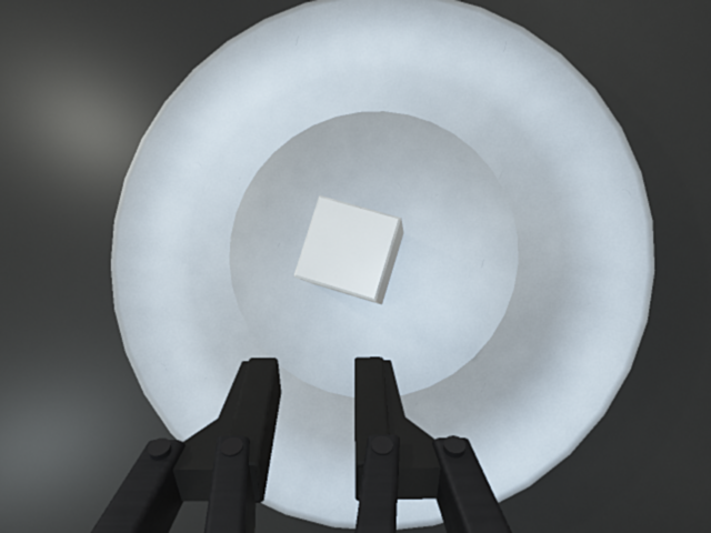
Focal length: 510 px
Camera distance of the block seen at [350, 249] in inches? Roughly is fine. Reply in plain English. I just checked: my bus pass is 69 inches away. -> Relative to the camera, the block seen at [350, 249] sits at a depth of 8 inches.
